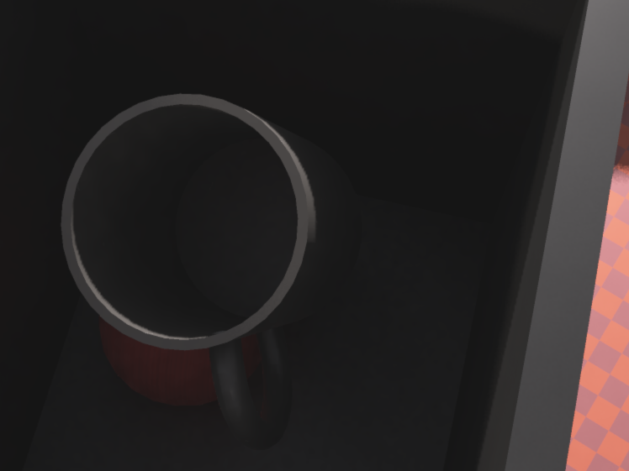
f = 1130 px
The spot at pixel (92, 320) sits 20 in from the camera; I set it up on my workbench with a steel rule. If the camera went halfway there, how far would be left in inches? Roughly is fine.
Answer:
10 in
